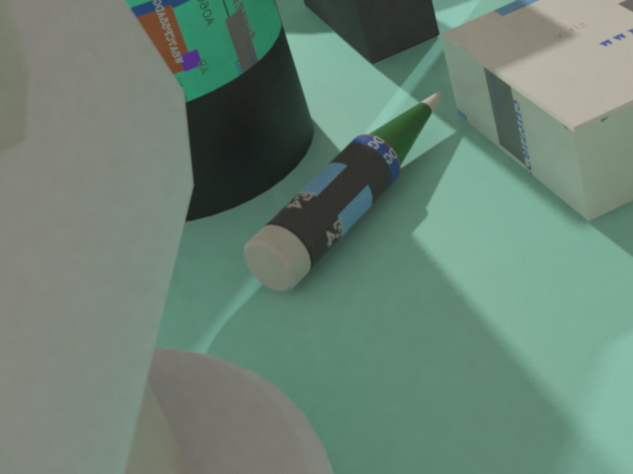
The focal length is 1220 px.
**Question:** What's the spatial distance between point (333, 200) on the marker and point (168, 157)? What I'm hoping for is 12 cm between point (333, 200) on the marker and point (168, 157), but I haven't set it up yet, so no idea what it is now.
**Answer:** approximately 13 cm

